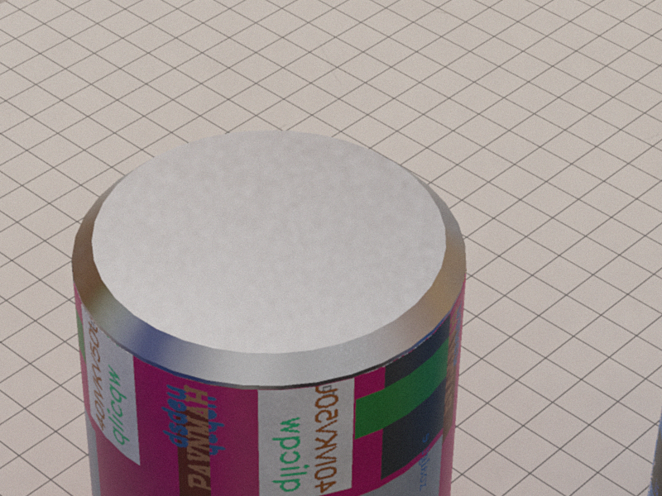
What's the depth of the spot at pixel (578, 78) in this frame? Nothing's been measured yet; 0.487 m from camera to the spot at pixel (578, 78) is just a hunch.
~0.621 m
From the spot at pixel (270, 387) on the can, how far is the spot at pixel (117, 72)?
~0.275 m
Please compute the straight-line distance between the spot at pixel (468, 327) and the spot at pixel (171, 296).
~0.173 m
